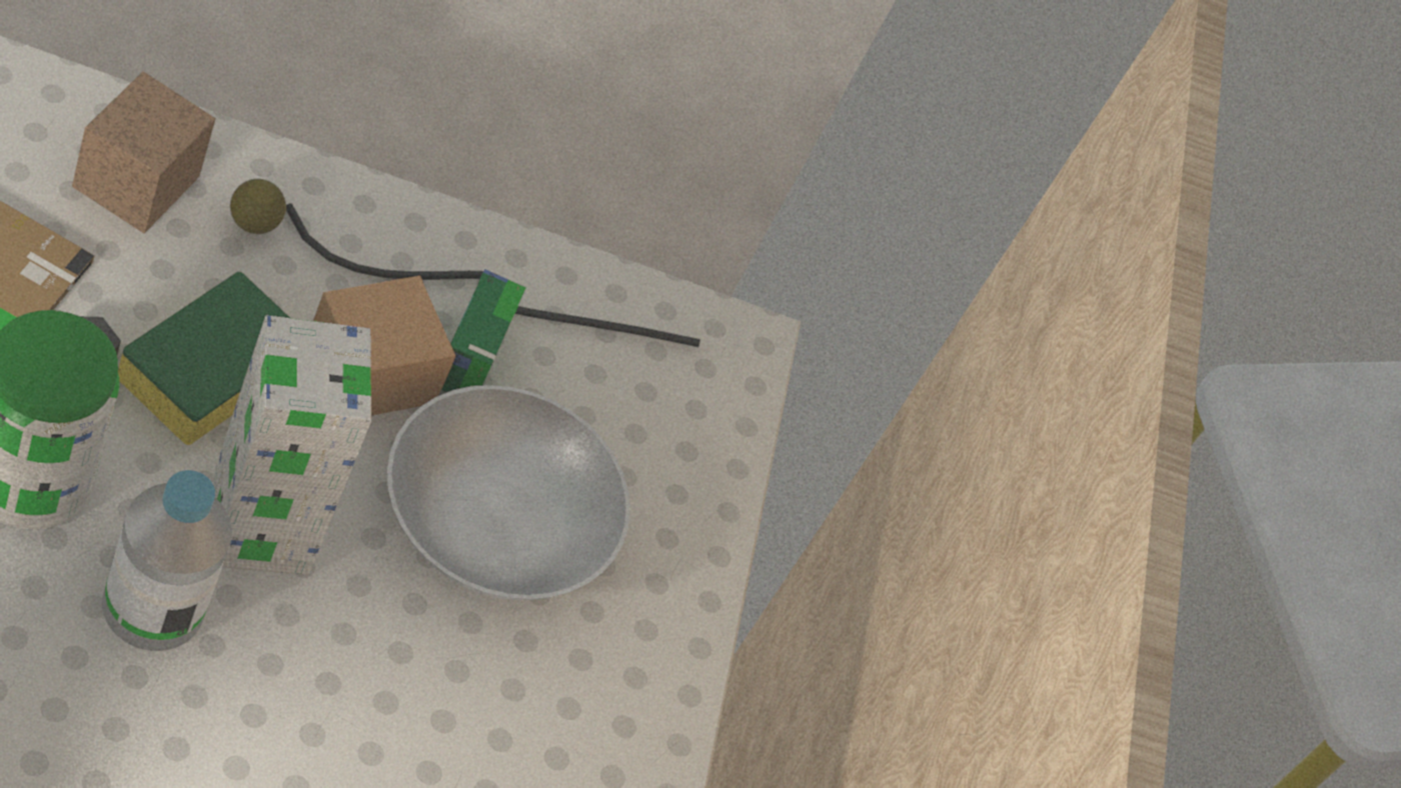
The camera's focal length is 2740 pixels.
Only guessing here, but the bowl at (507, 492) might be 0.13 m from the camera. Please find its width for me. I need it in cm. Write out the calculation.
Depth ≈ 186.2 cm
Edges: (393, 447), (624, 539)
Size in pixels = √((624 − 393)² + (539 − 447)²) = 249 px
Real size = depth × size in pixels / focal length = 186.2 × 249 / 2740 = 16.9 cm
